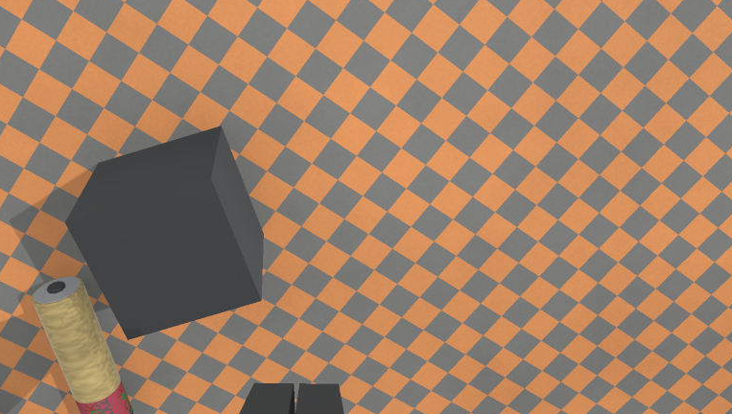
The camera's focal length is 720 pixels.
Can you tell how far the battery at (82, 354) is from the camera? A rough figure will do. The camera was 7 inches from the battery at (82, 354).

7 inches

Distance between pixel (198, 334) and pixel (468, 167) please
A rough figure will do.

3 inches

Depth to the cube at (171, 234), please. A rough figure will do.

6 inches

